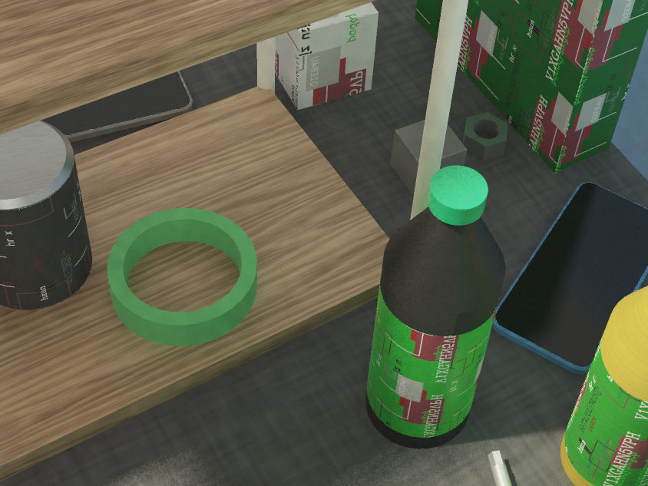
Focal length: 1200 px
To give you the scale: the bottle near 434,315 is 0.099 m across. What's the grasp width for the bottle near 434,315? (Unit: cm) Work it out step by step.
Actual span = 9.9 cm (given)
No estimate is needed, so the answer is 9.9 cm.
